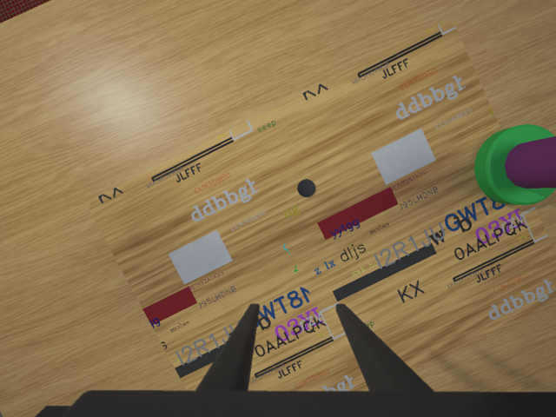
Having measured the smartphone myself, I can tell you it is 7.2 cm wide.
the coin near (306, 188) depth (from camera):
31.7 cm
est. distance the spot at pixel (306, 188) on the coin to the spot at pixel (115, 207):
22.6 cm
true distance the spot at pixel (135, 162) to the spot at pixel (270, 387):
31.8 cm
